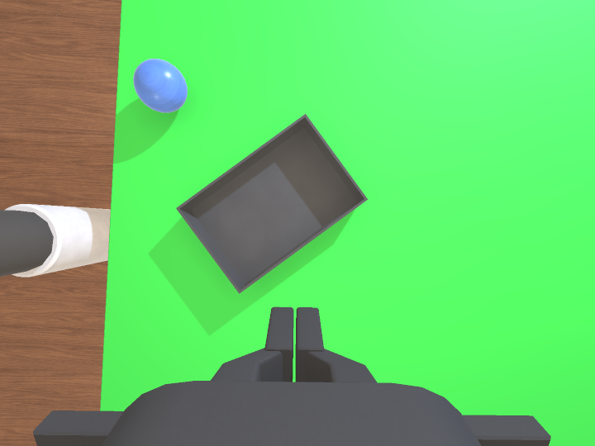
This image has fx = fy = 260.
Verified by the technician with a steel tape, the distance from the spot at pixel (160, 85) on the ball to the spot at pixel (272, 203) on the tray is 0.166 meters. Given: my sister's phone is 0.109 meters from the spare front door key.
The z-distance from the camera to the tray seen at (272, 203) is 0.315 meters.
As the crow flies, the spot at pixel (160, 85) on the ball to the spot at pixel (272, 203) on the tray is 0.166 meters.
